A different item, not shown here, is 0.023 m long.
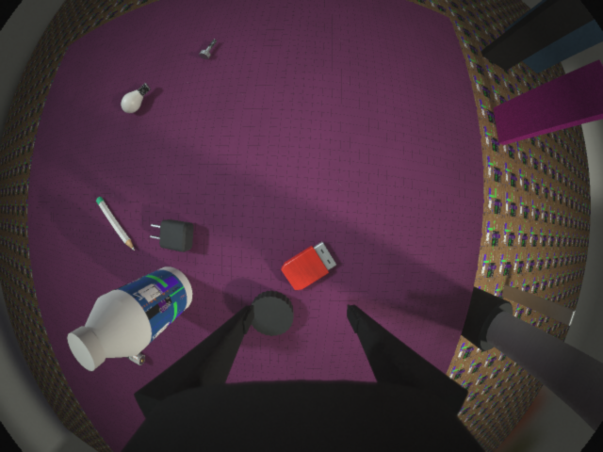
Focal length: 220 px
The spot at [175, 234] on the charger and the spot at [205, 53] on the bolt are 0.222 m apart.
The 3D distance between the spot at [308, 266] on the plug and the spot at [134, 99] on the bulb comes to 0.292 m.
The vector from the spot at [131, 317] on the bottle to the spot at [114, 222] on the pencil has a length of 0.158 m.
